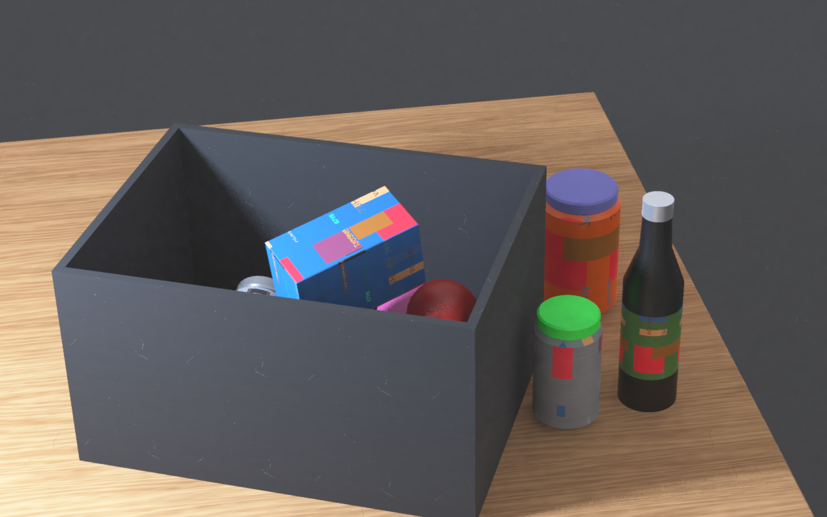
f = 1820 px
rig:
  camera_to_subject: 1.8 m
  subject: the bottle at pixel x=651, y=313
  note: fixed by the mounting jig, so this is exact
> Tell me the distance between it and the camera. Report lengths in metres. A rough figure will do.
1.8 m
